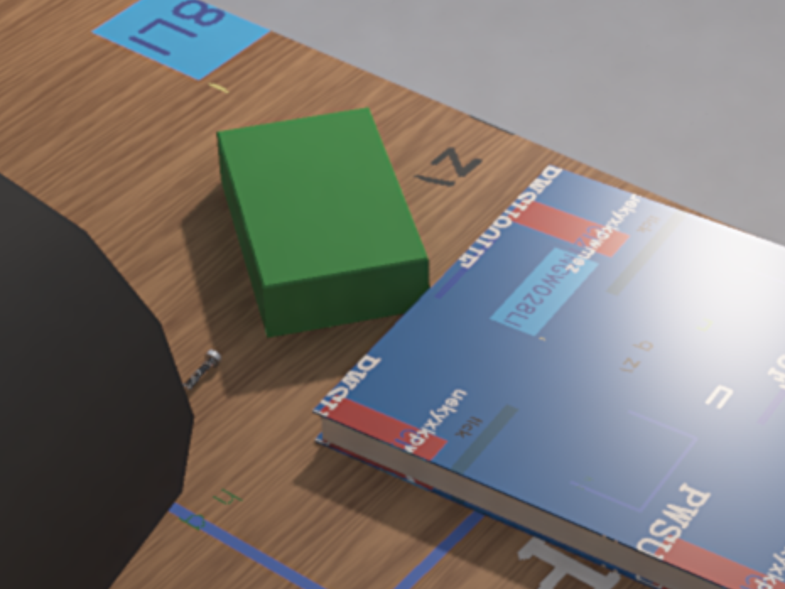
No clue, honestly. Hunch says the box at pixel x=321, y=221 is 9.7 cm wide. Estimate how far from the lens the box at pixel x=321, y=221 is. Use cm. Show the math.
Real size: about 5.8 cm
Edge pixels: (241, 243), (403, 195)
Size in the image = sqrt((403 - 241)^2 + (243 - 195)^2) = 169 px
Focal length: about 2390 px
Depth = focal length * real size / size in the image = 2390 * 5.8 / 169 = 82.0 cm
